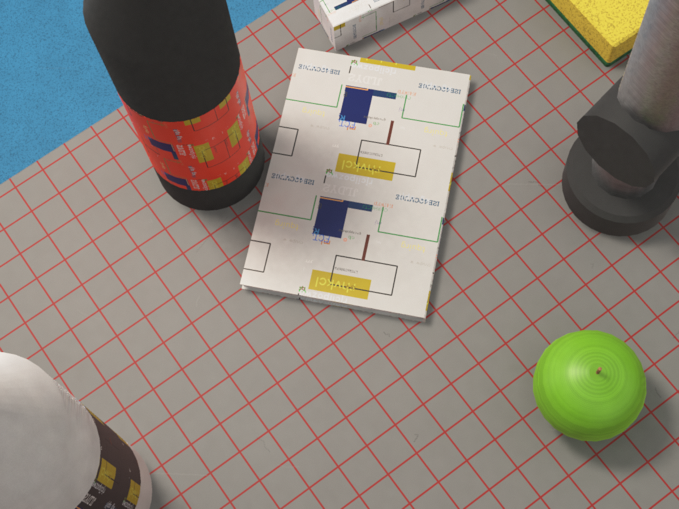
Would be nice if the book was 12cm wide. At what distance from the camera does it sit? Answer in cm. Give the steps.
Physical size ≈ 14.4 cm
Edges: (269, 165), (447, 199)
Size in the image = √((447 − 269)² + (199 − 165)²) = 181 px
Focal length ≈ 1140 px
Depth = focal length × physical size / size in the image = 1140 × 14.4 / 181 = 90.7 cm
